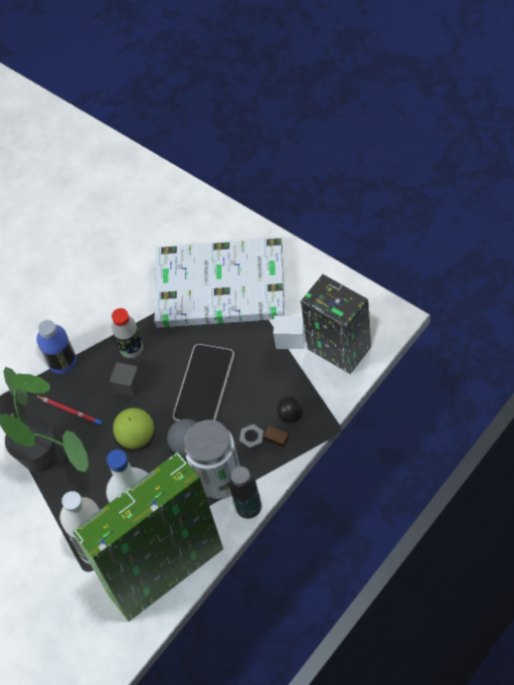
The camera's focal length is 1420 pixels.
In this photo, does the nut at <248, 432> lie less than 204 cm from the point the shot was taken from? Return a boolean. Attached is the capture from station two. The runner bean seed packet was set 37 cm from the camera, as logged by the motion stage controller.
false
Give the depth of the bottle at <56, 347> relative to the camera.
about 247 cm
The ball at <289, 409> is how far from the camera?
about 242 cm
